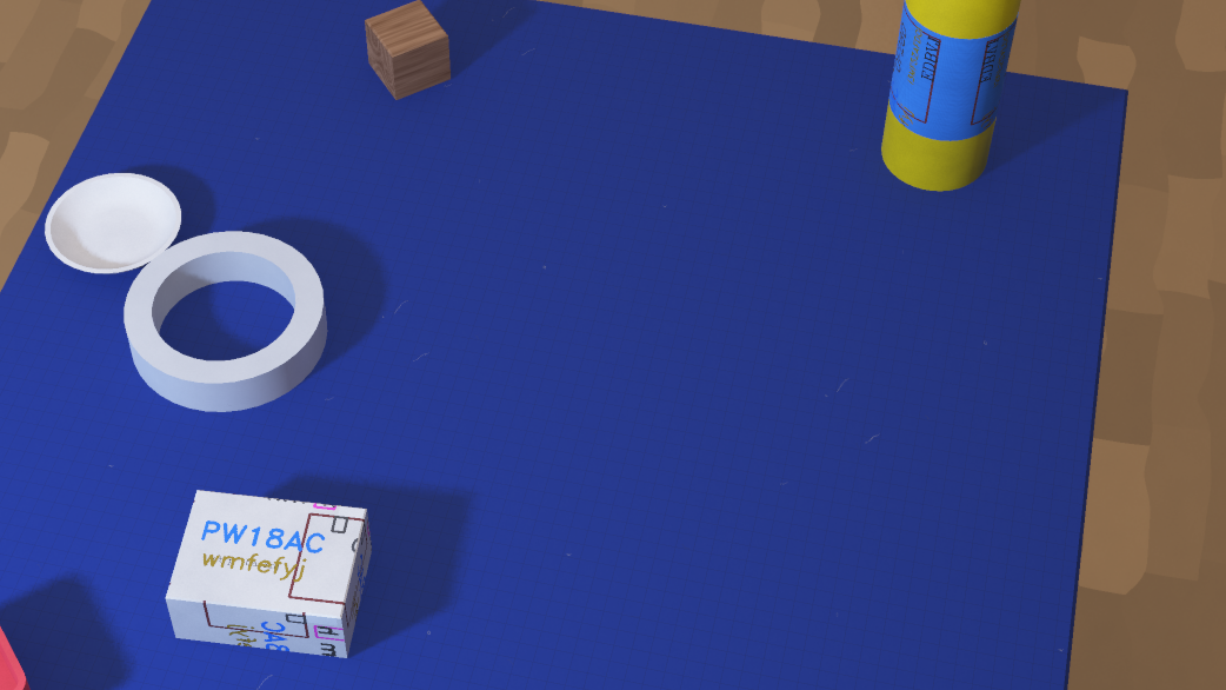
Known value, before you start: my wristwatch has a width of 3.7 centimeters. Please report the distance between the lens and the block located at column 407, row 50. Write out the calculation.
Actual span ≈ 5.0 cm
Edges: (370, 64), (446, 34)
Span in the image = √((446 - 370)² + (64 - 34)²) = 82 px
Focal length ≈ 2190 px
Depth = focal length × actual span / span in the image = 2190 × 5.0 / 82 = 133.5 cm
